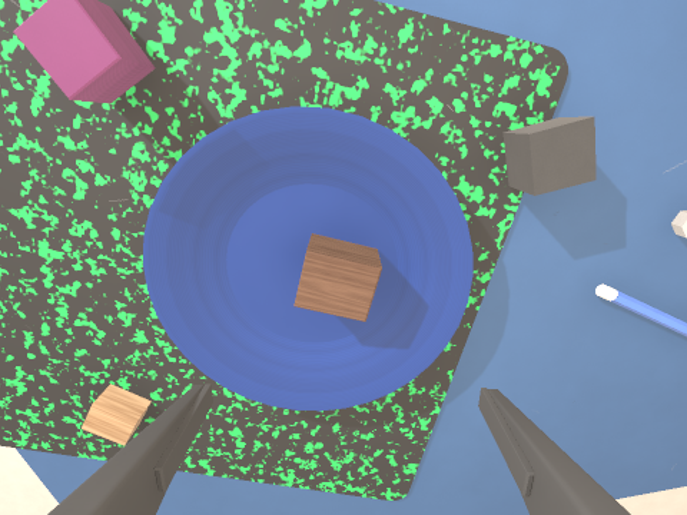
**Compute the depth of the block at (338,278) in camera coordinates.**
Depth: 20.2 cm.

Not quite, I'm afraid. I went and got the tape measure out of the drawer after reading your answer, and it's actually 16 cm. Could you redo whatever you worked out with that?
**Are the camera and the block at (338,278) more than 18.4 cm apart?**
No.

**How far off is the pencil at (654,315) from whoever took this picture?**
It's 19.6 cm away.

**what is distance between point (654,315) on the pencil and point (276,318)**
It comes to 21 cm.

